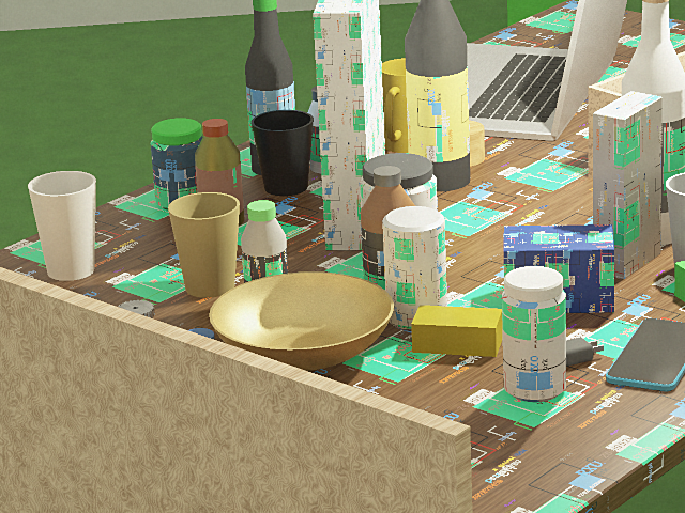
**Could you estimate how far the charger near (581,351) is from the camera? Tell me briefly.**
About 2.37m.

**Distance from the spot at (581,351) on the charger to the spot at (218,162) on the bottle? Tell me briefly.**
0.57m

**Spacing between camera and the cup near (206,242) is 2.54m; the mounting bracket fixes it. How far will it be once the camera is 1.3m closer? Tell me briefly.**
It works out to 1.24m.

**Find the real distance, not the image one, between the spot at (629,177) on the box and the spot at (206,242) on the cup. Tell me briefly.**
Straight line: 0.47m.

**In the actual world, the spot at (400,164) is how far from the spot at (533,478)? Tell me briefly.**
It comes to 0.55m.

